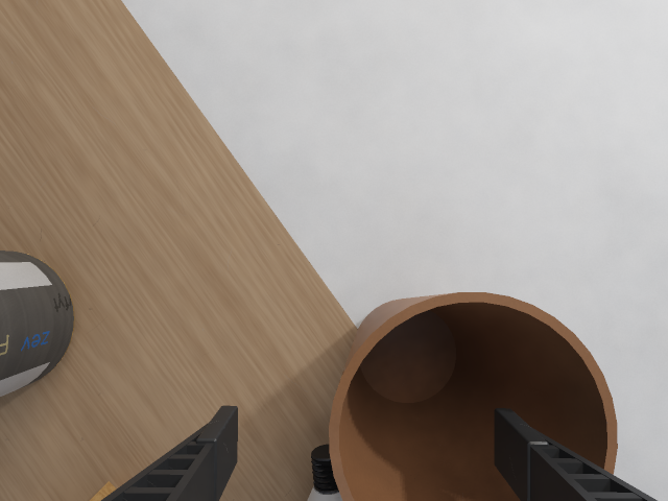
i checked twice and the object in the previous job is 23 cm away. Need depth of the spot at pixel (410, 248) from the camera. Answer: 22.8 cm.
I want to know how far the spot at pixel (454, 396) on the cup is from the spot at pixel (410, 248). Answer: 8 cm.
